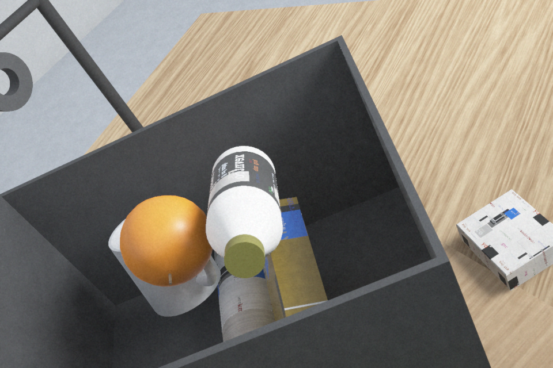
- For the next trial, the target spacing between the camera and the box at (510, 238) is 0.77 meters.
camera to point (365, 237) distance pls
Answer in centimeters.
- Roughly 73.1 cm.
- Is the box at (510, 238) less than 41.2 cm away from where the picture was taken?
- No.
